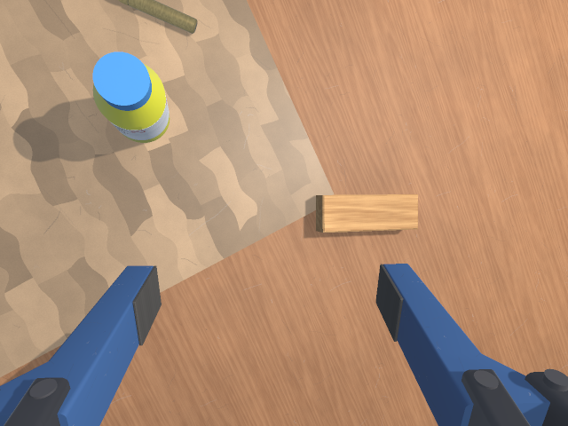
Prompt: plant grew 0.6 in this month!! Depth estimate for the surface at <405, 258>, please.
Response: 14.8 in

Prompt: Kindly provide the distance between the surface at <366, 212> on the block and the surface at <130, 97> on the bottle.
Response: 8.6 in

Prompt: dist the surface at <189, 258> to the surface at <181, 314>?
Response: 2 in

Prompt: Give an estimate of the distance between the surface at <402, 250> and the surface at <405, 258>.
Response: 0.4 in

